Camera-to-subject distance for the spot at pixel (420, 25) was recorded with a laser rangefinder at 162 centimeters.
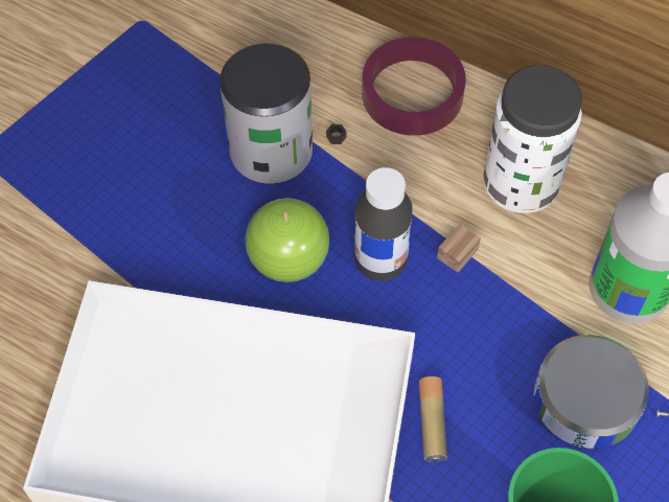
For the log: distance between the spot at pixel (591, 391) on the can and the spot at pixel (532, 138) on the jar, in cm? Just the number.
20.5
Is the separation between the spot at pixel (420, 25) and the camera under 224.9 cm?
yep
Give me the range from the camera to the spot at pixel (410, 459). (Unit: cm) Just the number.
95.5
